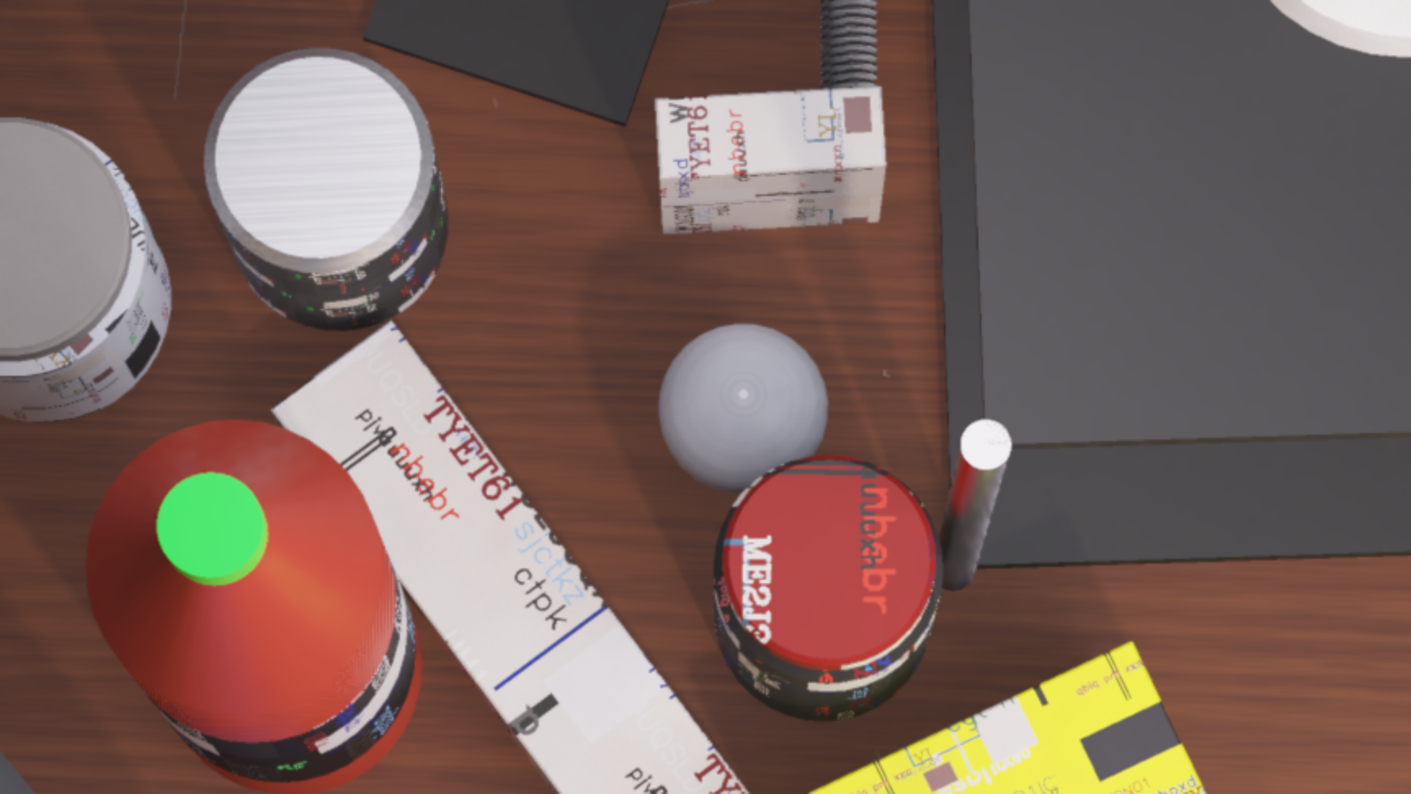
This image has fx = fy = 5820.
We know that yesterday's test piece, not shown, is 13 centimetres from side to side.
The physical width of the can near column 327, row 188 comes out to 7 centimetres.
